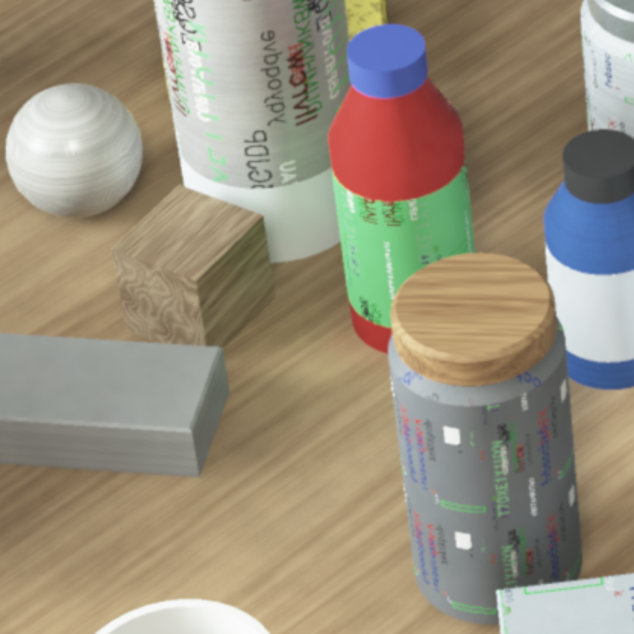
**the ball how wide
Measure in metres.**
Somewhere near 0.055 metres.

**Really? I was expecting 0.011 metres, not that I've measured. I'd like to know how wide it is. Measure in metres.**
Maybe 0.055 metres.

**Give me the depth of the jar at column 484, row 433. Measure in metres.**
Depth: 1.174 metres.

